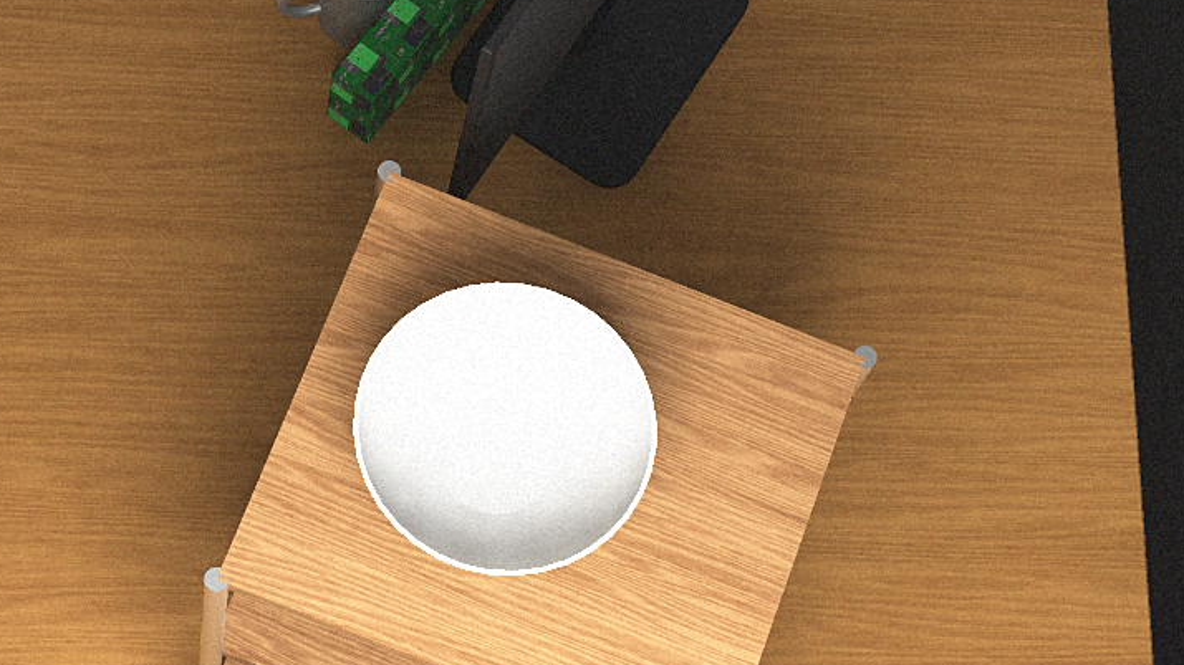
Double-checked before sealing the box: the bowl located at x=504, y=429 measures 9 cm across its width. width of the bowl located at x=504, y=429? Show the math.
True span = 9.0 cm (given)
There's nothing to calculate: the width is 9.0 cm.
